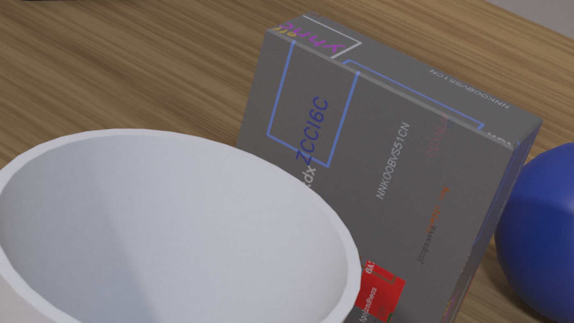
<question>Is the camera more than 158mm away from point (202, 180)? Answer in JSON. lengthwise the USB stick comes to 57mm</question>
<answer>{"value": true}</answer>
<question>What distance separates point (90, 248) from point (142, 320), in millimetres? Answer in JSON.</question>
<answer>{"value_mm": 28}</answer>
